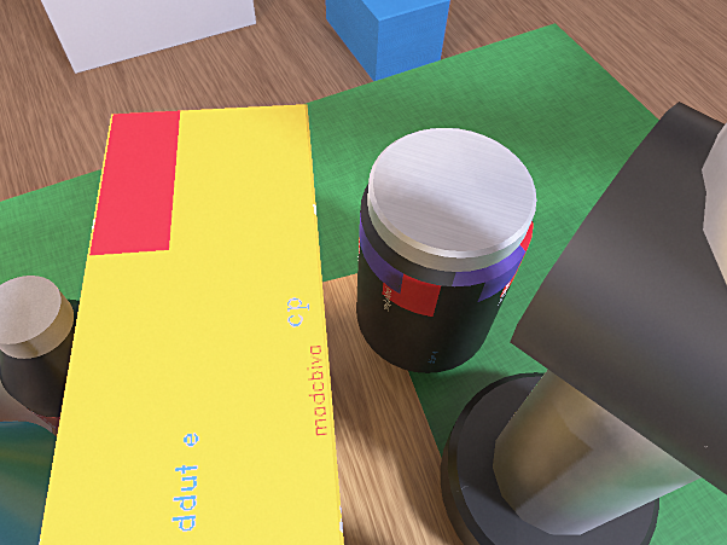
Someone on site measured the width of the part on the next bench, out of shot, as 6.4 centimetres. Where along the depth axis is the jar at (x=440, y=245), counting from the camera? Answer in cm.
25 centimetres.
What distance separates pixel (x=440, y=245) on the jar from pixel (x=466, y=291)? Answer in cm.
3 centimetres.
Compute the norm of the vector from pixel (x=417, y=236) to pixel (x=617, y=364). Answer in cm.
12.4 centimetres.
